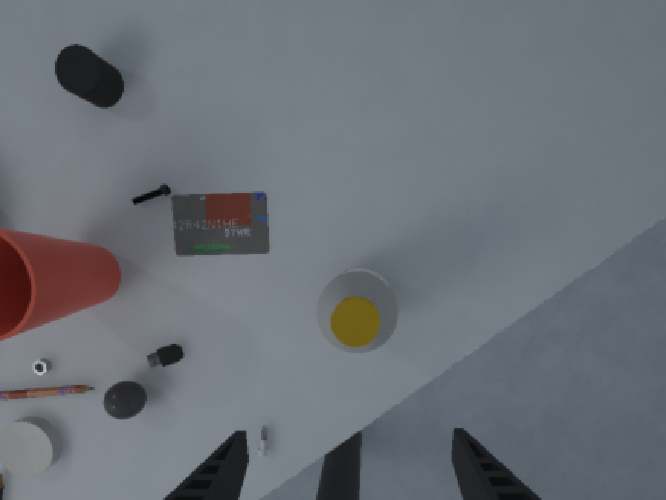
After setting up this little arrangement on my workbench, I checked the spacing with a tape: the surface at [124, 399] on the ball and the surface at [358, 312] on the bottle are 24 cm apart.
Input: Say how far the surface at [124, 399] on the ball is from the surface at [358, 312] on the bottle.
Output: I get 24 cm.
